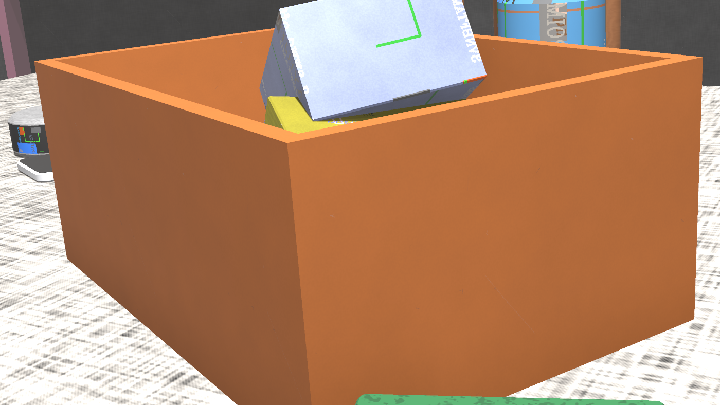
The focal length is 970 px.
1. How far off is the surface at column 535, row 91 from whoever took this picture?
Approximately 0.36m
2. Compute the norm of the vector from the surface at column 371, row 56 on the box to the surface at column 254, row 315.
Approximately 0.133m
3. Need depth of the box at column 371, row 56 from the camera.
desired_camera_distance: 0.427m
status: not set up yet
Approximately 0.426m
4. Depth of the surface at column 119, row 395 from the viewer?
Approximately 0.409m
